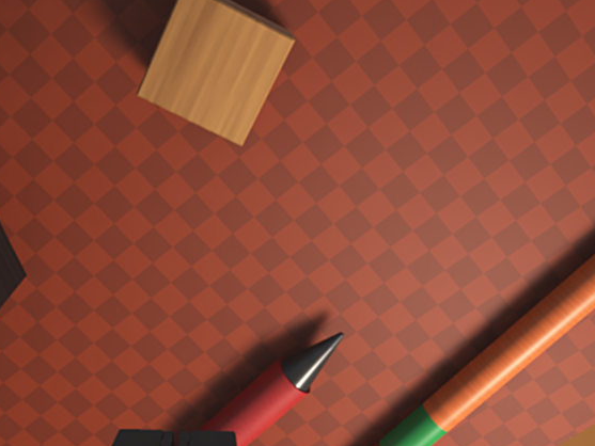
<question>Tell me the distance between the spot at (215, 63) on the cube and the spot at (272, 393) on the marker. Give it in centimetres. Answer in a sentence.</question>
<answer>Measured in 3D, the distance from the spot at (215, 63) on the cube to the spot at (272, 393) on the marker is 9.8 cm.</answer>
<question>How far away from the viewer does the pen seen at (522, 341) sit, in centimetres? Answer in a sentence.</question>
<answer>The range from the camera to the pen seen at (522, 341) is 19.3 cm.</answer>
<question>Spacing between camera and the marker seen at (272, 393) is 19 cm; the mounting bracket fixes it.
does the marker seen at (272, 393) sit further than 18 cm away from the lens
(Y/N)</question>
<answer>Y.</answer>
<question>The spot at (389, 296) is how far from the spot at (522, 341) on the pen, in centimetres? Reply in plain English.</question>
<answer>Straight-line distance, the spot at (522, 341) on the pen to the spot at (389, 296): 3.9 cm.</answer>
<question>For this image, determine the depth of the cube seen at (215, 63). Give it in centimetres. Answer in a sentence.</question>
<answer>The camera is separated from the cube seen at (215, 63) by 14.3 cm.</answer>
